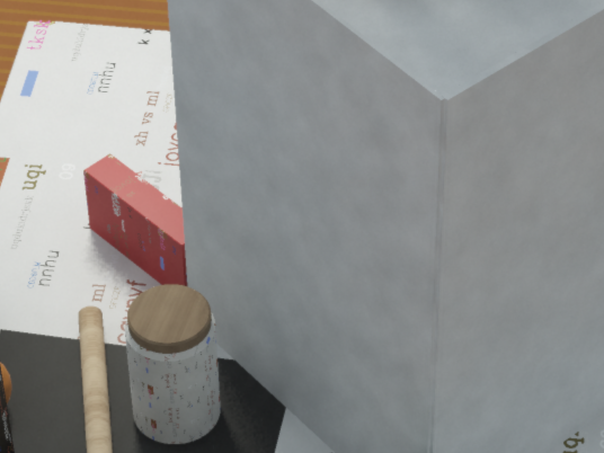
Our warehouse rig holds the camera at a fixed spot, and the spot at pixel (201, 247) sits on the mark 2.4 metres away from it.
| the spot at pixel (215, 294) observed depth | 2.4 metres |
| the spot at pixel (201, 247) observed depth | 2.4 metres |
